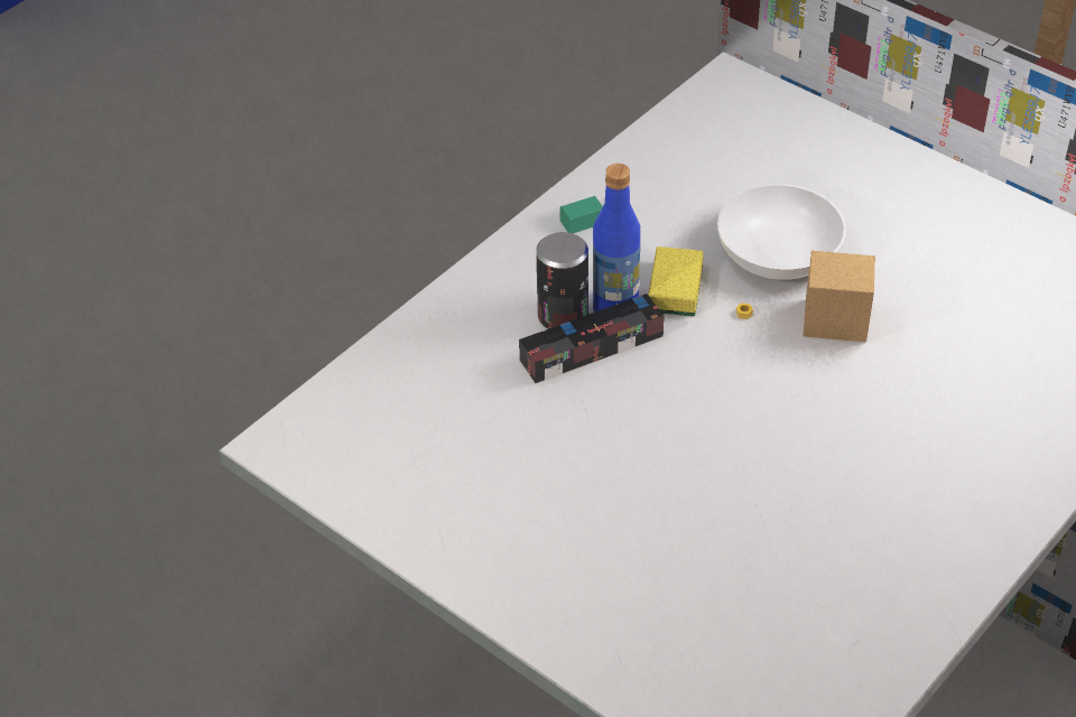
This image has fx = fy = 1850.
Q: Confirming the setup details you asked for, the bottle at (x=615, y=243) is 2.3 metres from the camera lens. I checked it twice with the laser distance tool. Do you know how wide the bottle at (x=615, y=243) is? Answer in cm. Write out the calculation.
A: Depth = 230.0 cm (from the question)
Edges: (593, 238), (640, 238)
Size in the image = 640 − 593 = 47 px
True size = depth × size in the image / focal length = 230.0 × 47 / 1850 = 5.8 cm
